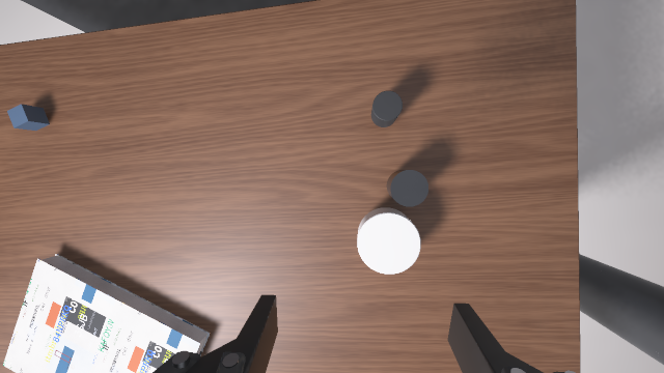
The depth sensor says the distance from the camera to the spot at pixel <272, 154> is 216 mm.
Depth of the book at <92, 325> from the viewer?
229 mm
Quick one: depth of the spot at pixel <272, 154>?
216 mm
